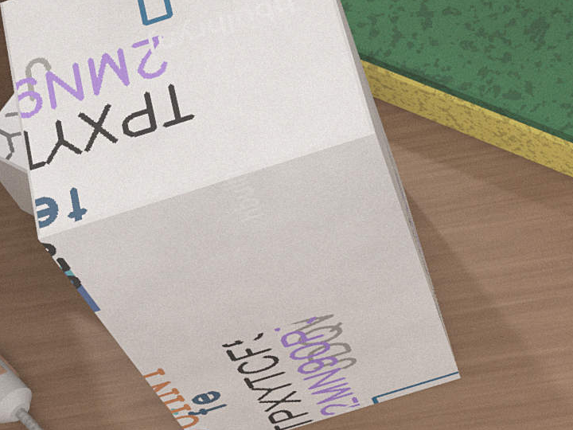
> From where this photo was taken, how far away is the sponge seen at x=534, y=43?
In camera coordinates, the sponge seen at x=534, y=43 has a depth of 0.468 metres.
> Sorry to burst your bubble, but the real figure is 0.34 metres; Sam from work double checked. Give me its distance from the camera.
The scene depth at the sponge seen at x=534, y=43 is 0.34 metres.
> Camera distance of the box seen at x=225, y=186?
The depth of the box seen at x=225, y=186 is 0.253 metres.
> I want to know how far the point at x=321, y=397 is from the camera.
The camera is separated from the point at x=321, y=397 by 0.323 metres.
